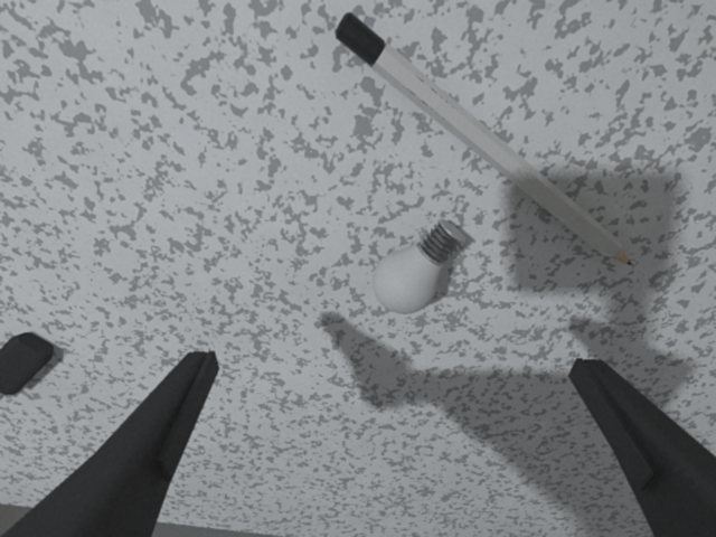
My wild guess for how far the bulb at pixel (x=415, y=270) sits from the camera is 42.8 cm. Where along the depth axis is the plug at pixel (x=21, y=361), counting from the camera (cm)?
Around 16.3 cm

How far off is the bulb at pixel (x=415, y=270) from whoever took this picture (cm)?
Around 12.3 cm

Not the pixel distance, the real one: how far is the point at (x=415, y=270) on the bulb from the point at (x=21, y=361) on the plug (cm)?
Around 18 cm

